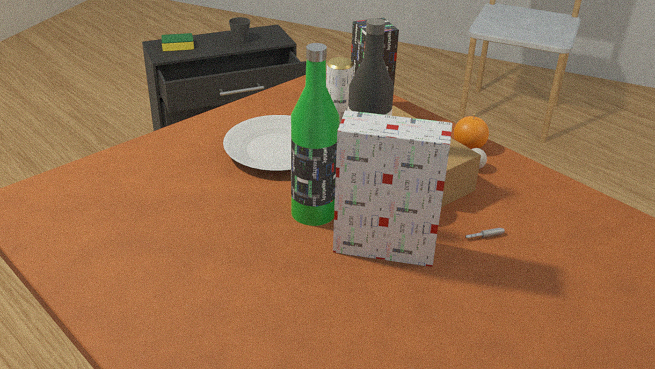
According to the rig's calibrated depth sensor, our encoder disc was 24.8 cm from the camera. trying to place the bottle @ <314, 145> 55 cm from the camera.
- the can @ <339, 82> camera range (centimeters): 138
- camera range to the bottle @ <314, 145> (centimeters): 107.3
